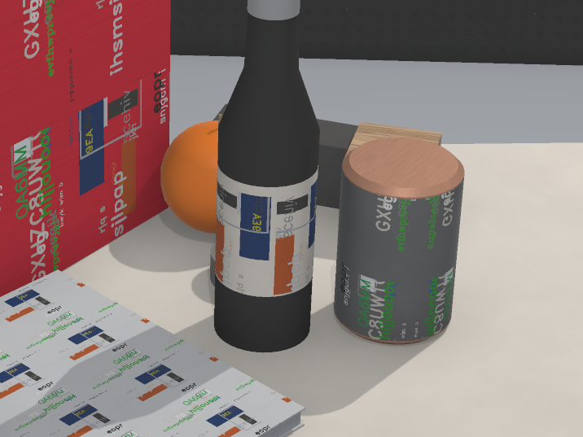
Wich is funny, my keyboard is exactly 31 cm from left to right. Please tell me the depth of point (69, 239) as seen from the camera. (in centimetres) 124 cm
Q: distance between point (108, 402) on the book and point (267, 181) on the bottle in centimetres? 16 cm
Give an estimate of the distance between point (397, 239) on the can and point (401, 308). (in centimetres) 5 cm
